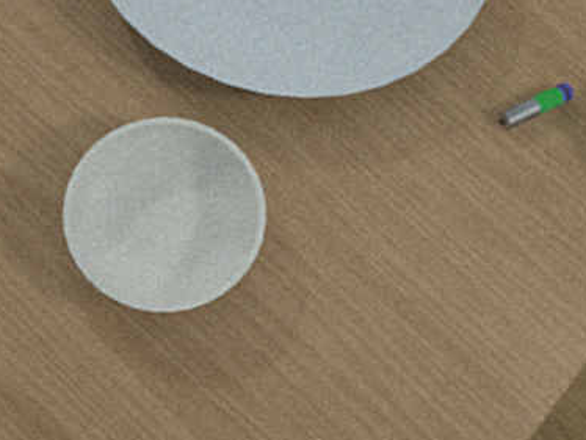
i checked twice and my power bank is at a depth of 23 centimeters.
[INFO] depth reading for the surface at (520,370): 36 centimeters
